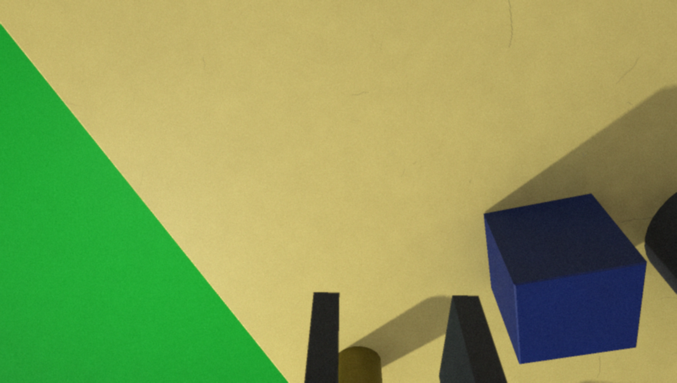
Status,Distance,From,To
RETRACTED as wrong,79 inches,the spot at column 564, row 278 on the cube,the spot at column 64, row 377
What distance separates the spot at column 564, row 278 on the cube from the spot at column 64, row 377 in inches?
81.6 inches
